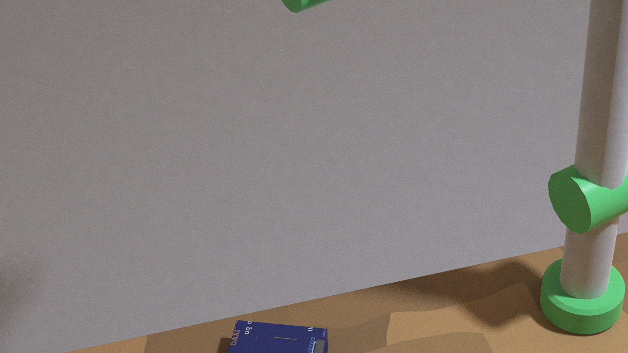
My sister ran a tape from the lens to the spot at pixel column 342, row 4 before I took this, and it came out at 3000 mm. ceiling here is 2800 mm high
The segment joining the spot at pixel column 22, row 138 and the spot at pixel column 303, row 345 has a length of 1667 mm.
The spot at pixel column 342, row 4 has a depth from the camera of 3000 mm.
